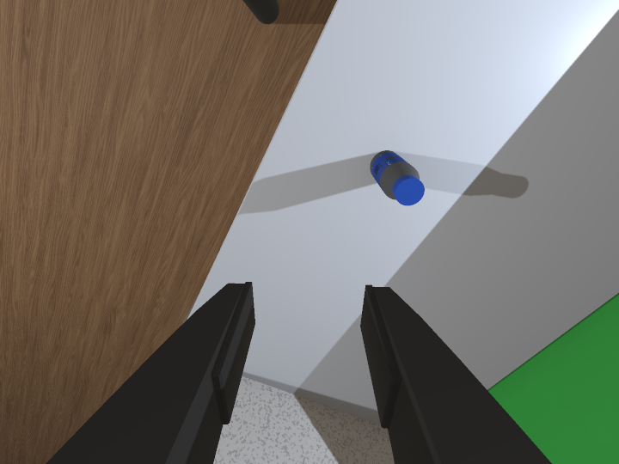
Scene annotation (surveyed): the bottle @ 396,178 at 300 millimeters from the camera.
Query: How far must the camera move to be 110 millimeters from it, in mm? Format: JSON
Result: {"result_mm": 190}
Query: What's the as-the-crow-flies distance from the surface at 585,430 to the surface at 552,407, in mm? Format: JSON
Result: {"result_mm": 53}
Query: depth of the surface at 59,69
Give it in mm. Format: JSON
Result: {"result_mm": 1081}
